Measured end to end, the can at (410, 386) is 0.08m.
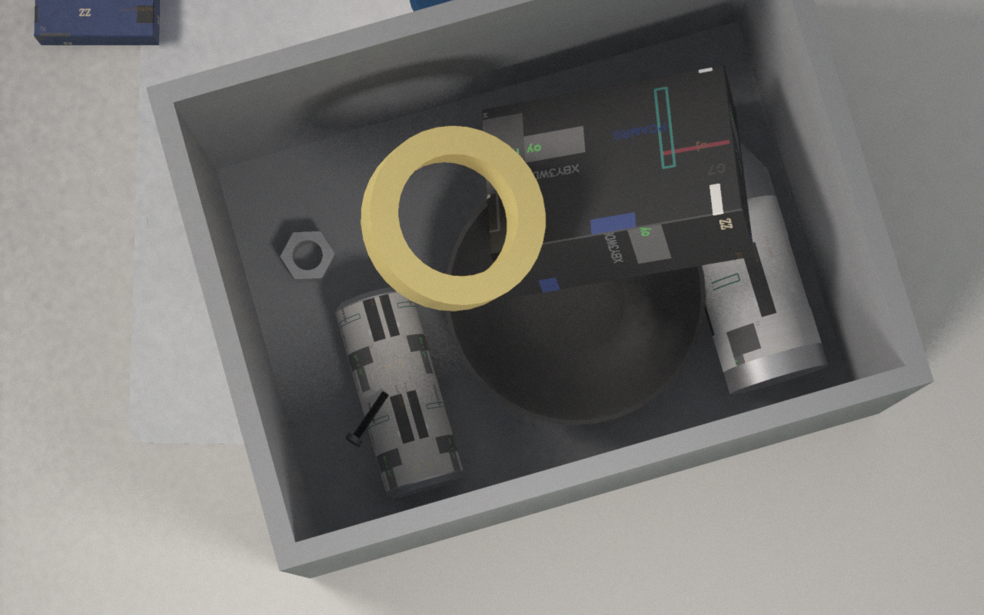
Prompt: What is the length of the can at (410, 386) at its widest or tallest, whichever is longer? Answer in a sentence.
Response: Along its longest axis, the can at (410, 386) measures 0.08m.

